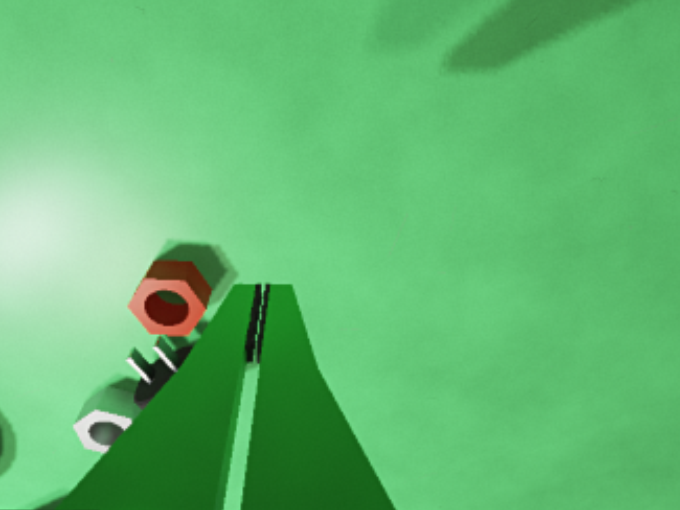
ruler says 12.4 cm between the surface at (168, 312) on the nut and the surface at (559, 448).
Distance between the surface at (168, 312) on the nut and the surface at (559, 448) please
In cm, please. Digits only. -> 12.4
